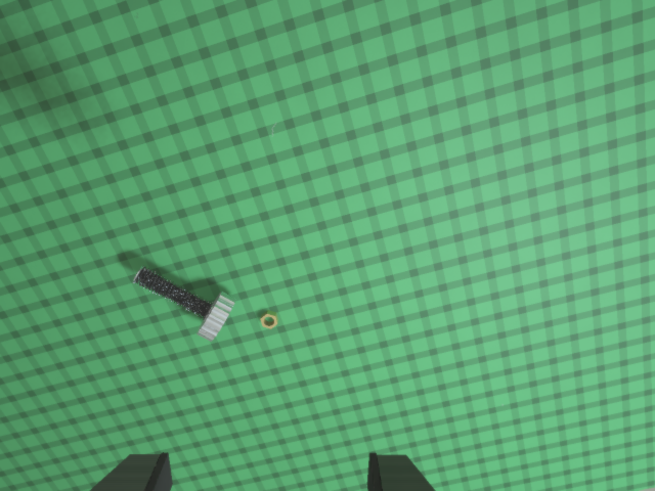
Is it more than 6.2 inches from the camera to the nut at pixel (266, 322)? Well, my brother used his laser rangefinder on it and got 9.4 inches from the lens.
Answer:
yes
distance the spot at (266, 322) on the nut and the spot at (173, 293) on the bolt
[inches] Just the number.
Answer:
2
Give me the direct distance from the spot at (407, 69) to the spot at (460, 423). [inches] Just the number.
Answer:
8.1
